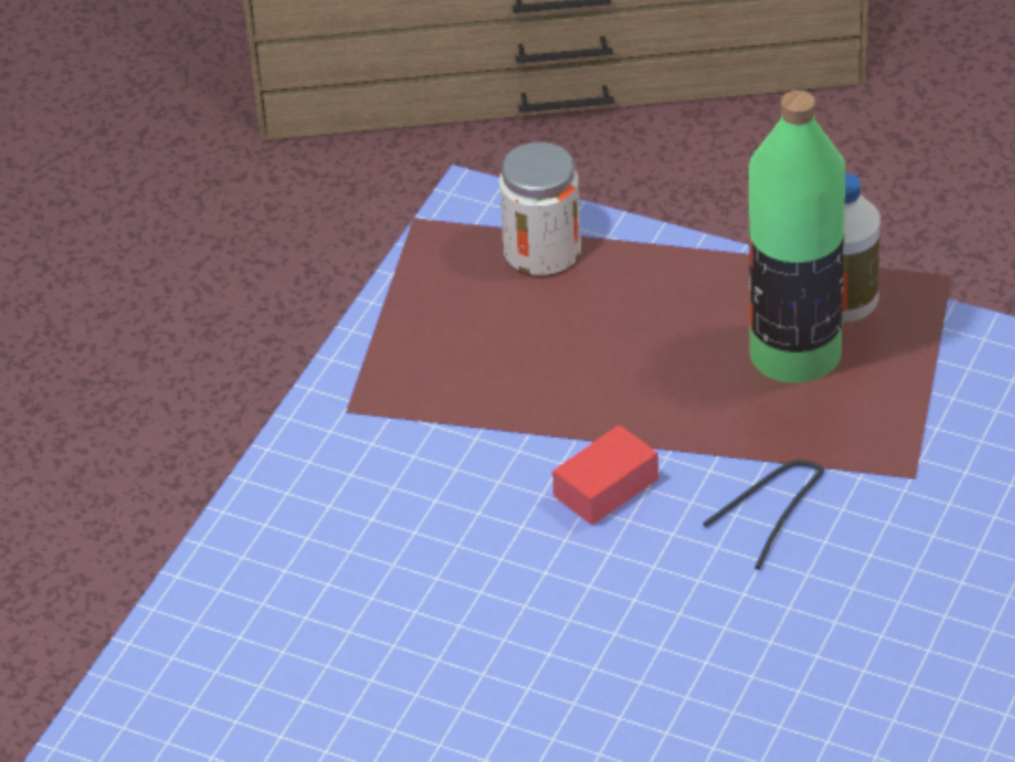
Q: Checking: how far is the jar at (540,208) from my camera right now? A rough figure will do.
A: The jar at (540,208) sits 346cm from the camera.
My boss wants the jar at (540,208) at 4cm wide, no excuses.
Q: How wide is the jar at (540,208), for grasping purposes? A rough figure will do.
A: In reality, the jar at (540,208) is 7cm wide.
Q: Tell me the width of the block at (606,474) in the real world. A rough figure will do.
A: The true width of the block at (606,474) is 6cm.
